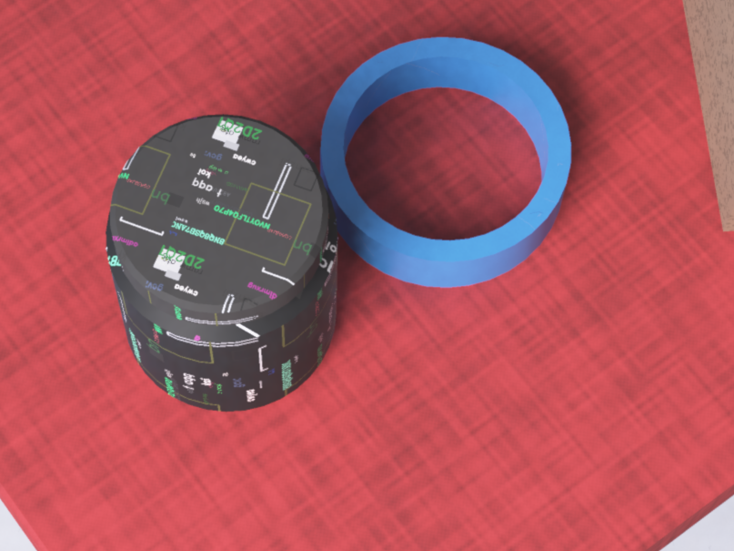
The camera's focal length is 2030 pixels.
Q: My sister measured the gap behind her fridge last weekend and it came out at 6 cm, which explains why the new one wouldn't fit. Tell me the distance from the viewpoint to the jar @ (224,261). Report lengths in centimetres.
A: 65.9 centimeters
